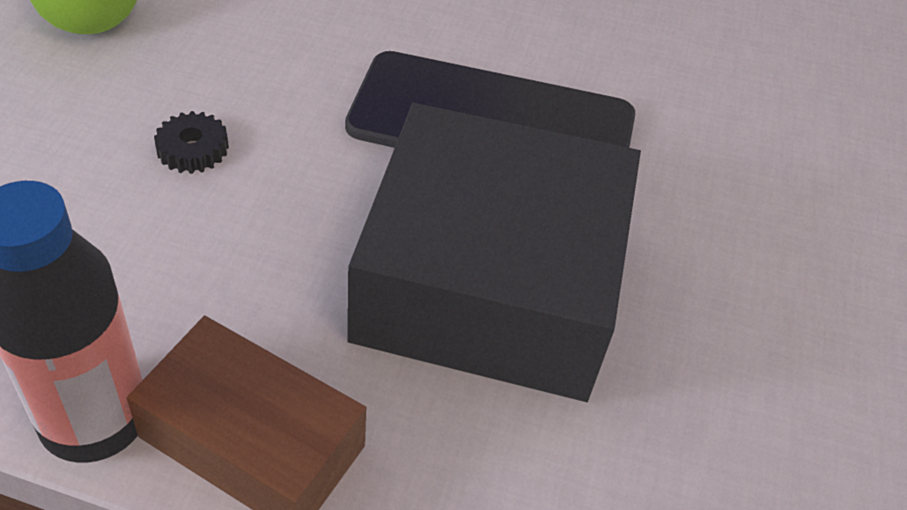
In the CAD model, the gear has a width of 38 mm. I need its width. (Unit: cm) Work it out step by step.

True span ≈ 3.8 cm (from the question)
So the width is 3.8 cm.
